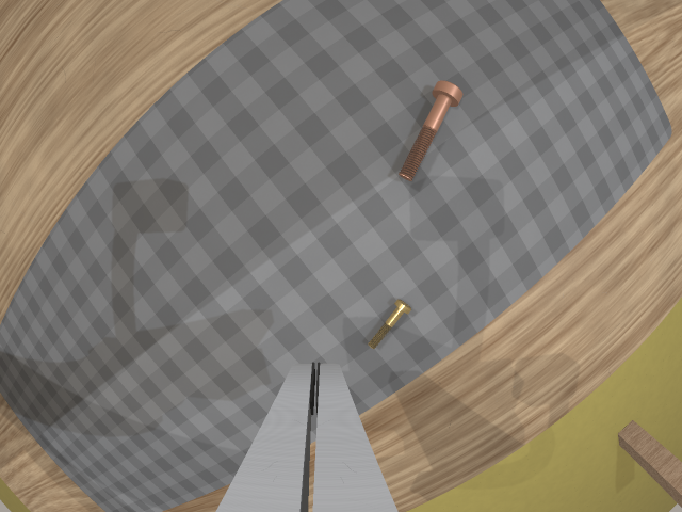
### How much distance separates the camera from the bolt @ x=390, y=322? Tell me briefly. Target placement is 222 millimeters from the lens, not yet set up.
About 174 millimeters from the camera.

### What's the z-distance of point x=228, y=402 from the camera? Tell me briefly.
That's 190 millimeters.

